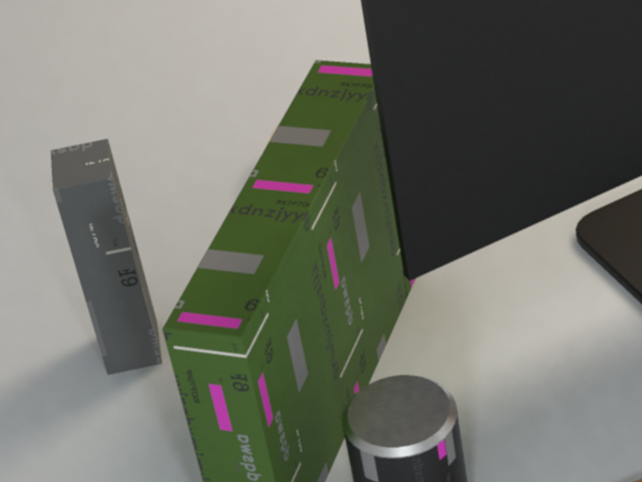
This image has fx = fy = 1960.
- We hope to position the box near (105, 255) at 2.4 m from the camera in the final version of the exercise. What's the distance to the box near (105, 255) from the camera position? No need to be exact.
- roughly 1.4 m
